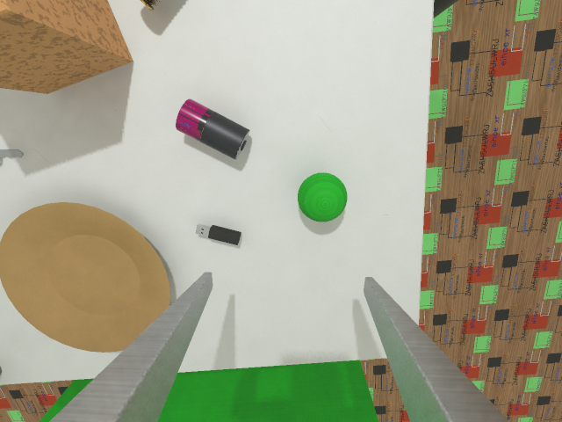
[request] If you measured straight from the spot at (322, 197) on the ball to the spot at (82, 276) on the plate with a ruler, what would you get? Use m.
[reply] Roughly 0.246 m
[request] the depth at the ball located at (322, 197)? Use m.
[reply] Roughly 0.2 m
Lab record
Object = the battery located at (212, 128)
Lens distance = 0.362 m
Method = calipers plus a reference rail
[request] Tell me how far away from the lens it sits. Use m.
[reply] 0.362 m
